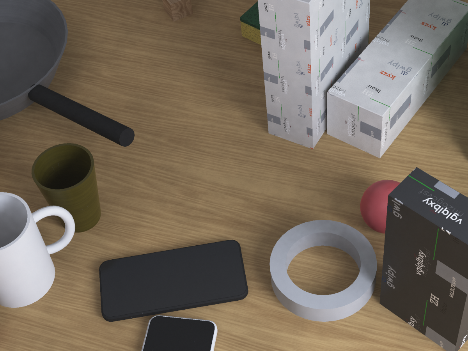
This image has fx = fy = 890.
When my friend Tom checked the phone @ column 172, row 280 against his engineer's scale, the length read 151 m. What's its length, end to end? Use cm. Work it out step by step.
151 m can't be right, so I'll go by the picture.
Depth: about 92.3 cm
Edge pixels: (100, 292), (244, 268)
Apparent size = sqrt((244 - 100)^2 + (292 - 268)^2) = 146 px
Physical size = depth * apparent size / focal length = 92.3 * 146 / 890 = 15.1 cm
